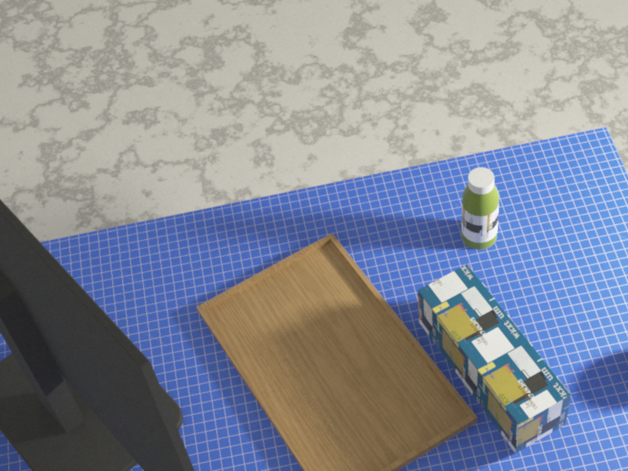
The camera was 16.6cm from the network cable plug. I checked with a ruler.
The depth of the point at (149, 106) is 255.2cm.
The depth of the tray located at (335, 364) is 137.7cm.
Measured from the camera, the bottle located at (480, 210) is 139.3cm away.
